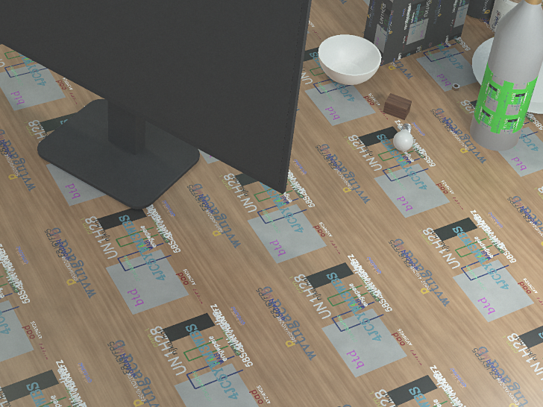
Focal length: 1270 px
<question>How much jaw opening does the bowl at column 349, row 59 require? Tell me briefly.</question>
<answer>Somewhere near 0.11 meters.</answer>
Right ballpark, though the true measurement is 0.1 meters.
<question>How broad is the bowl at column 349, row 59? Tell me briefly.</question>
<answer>That's given as 0.1 meters.</answer>
